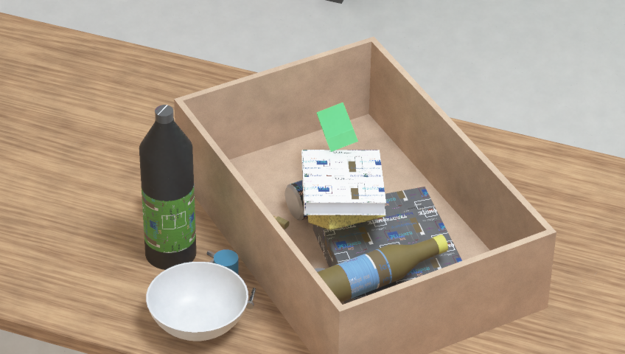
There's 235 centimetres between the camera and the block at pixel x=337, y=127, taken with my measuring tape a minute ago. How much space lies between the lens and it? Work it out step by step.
Distance = 235.0 cm (your figure)
Answer: 235.0 cm
